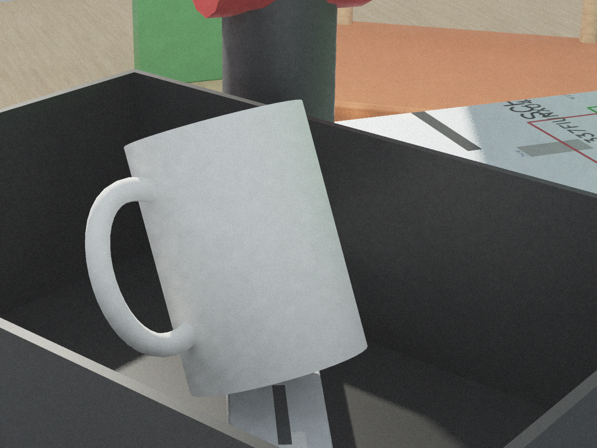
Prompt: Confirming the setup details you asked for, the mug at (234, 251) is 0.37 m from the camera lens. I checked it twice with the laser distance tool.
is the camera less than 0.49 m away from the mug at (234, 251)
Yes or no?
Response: Yes

